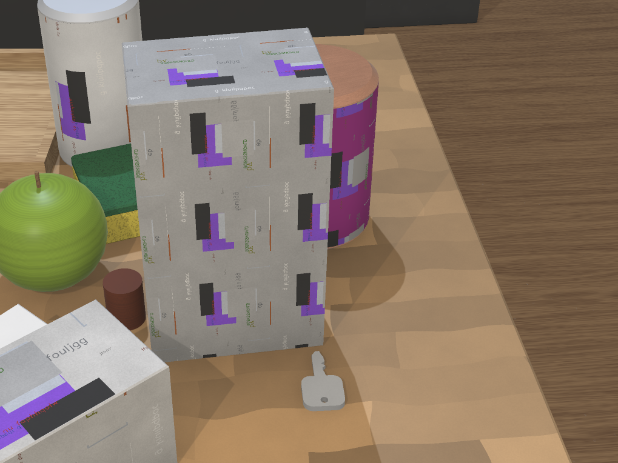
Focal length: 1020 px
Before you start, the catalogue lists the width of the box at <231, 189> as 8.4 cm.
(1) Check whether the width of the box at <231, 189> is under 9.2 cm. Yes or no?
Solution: yes
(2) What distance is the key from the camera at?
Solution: The camera is 47.7 cm from the key.
